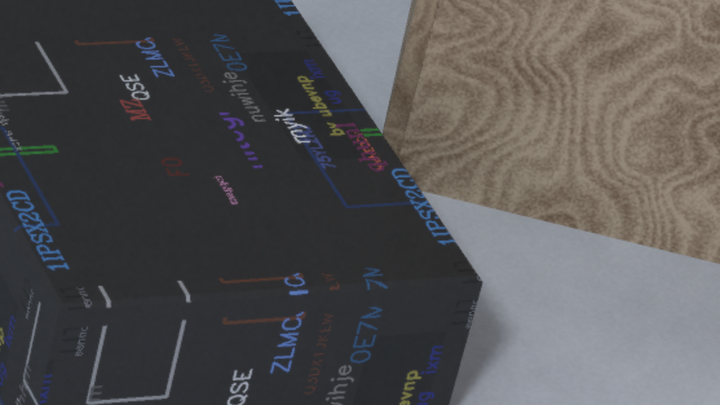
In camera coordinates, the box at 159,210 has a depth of 71.1 cm.
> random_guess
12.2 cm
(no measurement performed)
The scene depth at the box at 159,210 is 71.1 cm.
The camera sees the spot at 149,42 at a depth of 75.1 cm.
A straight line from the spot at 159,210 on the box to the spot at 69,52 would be 4.5 cm long.
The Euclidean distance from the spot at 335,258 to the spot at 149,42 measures 6.2 cm.
